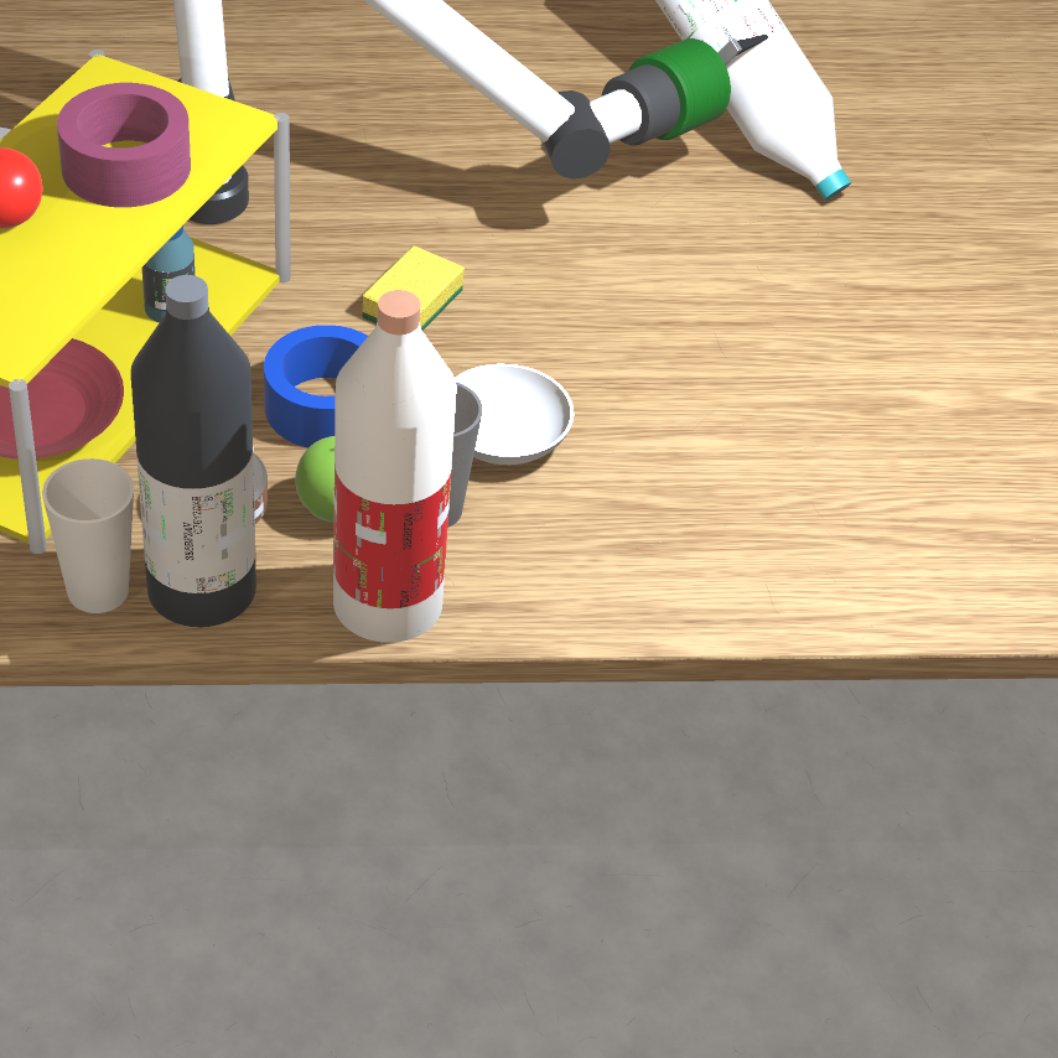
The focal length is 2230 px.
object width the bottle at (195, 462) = 9 cm
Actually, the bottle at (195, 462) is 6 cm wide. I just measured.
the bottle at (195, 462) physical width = 6 cm
